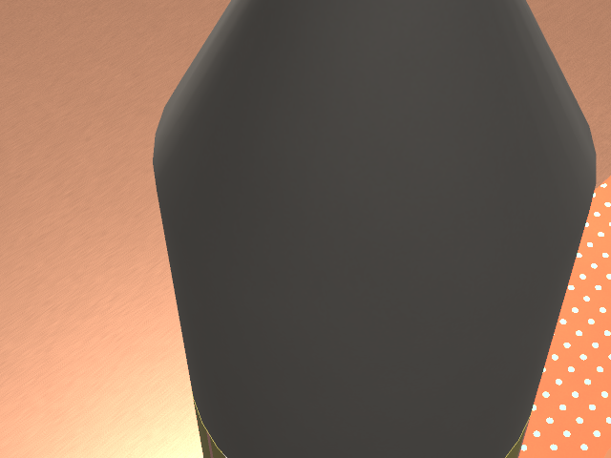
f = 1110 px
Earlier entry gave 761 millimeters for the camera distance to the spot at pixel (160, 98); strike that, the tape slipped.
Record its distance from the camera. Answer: 1459 millimeters
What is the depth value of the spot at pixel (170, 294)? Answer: 1260 millimeters
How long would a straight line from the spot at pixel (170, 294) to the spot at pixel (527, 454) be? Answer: 860 millimeters
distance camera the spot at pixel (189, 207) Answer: 204 millimeters
